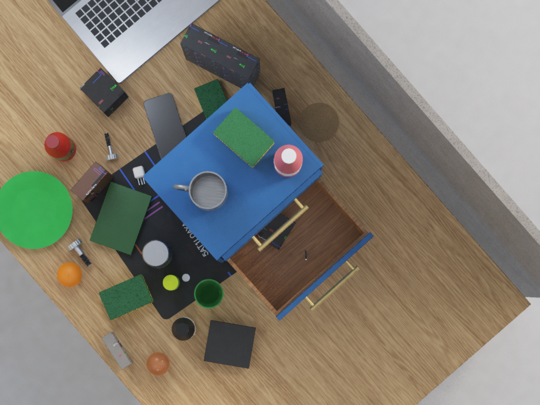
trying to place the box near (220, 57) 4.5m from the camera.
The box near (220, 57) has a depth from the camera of 4.1m.
